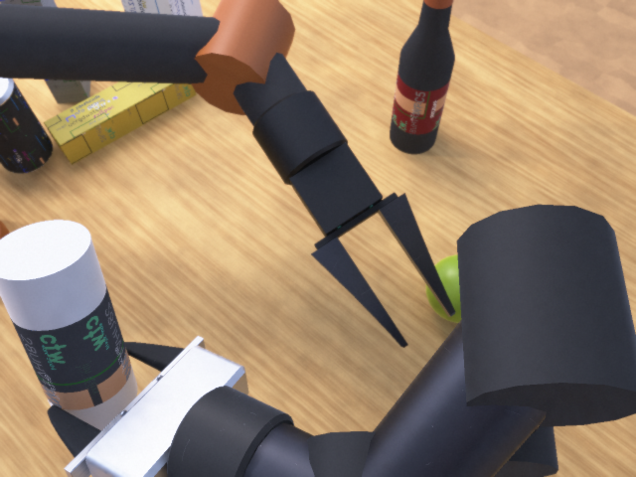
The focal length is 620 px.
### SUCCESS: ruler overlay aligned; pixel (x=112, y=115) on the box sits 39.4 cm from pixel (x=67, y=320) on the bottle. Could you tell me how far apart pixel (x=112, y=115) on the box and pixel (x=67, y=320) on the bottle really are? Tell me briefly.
Straight line: 39.4 cm.

